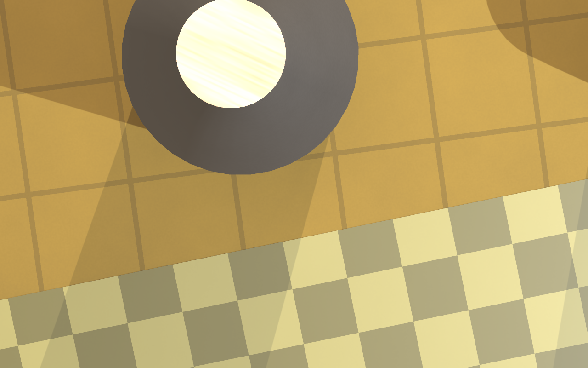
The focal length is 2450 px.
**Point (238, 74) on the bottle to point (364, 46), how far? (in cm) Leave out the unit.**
30.4

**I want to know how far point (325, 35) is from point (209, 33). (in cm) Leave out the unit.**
9.7

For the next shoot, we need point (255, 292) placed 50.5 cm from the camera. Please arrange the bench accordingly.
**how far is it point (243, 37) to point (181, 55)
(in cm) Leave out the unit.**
1.8

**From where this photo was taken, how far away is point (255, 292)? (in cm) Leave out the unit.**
97.3

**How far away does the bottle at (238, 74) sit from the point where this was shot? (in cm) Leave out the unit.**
66.8

